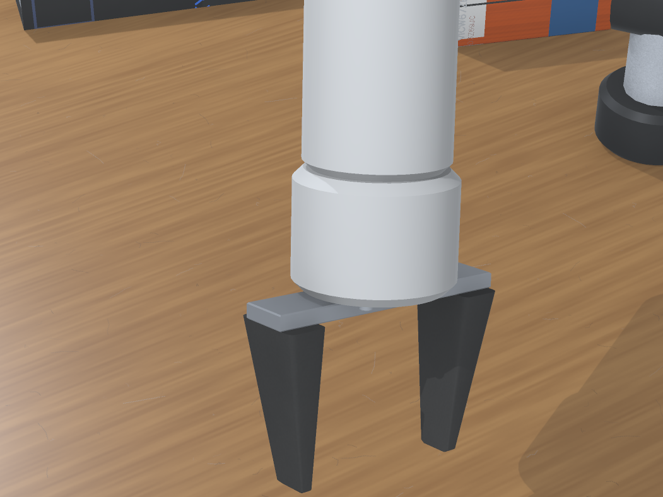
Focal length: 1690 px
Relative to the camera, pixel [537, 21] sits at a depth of 1.12 m.
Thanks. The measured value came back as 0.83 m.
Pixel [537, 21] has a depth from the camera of 0.83 m.
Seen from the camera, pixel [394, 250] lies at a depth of 0.42 m.
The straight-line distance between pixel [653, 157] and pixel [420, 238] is 0.34 m.
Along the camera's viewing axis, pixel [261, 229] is 0.71 m out.
